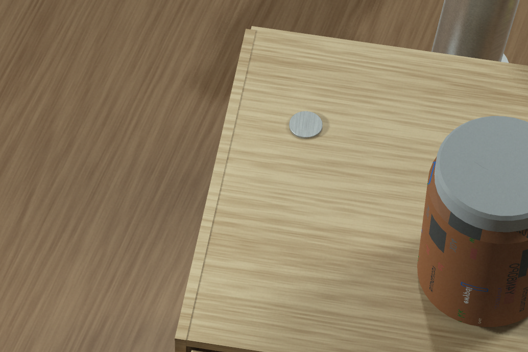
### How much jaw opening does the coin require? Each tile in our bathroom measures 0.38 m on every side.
approximately 0.02 m

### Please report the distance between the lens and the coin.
approximately 1.55 m

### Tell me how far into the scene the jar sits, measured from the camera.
approximately 1.38 m

